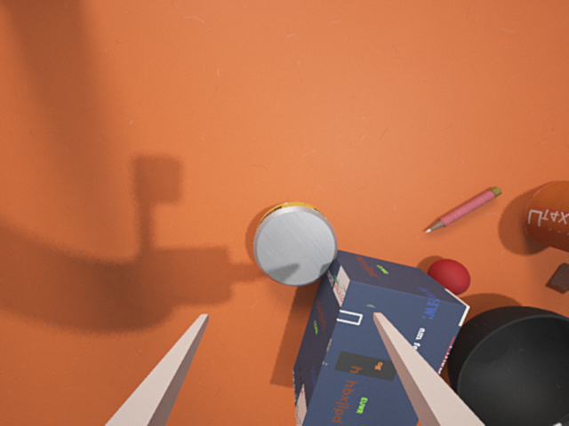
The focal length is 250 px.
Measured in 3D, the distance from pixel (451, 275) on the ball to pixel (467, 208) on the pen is 7.5cm.
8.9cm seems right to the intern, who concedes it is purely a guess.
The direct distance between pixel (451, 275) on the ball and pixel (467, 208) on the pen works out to 7.5cm.
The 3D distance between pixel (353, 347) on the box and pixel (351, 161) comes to 17.9cm.
